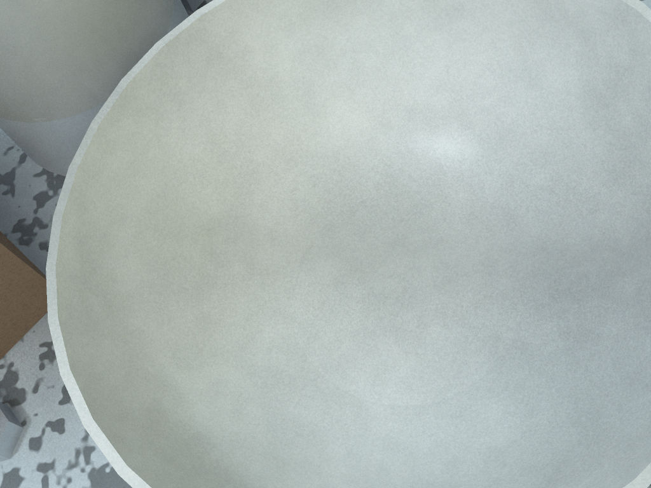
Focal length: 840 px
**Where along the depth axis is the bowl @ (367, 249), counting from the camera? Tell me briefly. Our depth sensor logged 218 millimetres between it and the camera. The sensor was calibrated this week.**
Depth: 218 millimetres.

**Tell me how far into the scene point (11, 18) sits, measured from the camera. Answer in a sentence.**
It's 190 millimetres away.

